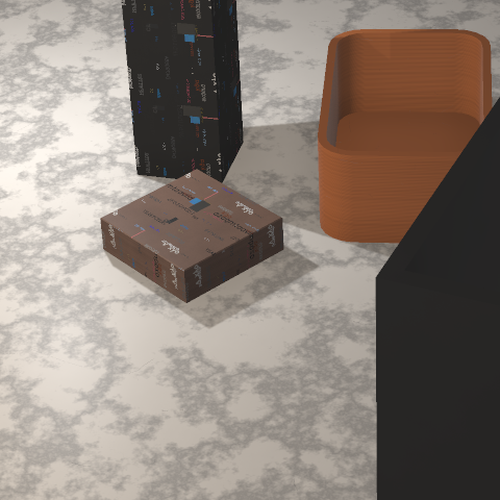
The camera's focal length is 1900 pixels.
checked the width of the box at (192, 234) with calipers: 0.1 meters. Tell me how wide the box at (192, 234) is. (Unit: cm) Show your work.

True size ≈ 10.0 cm (given)
No estimate is needed, so the answer is 10.0 cm.
